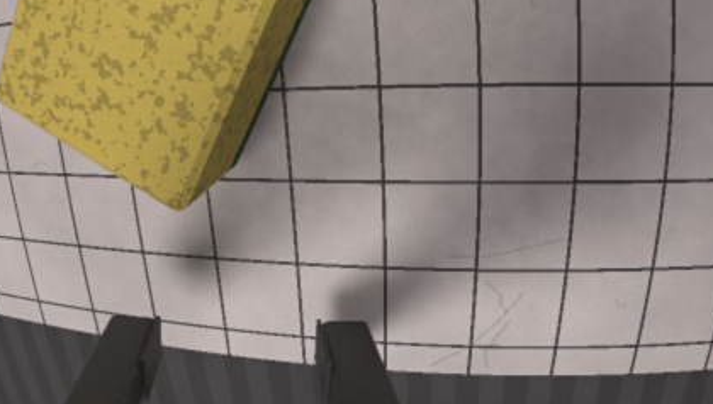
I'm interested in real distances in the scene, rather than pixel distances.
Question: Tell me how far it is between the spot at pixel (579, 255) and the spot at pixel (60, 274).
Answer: 170mm.

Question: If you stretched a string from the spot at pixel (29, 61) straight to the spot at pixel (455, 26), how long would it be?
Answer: 105mm.

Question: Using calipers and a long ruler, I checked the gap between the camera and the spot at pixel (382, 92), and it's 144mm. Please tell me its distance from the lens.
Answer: 144mm.

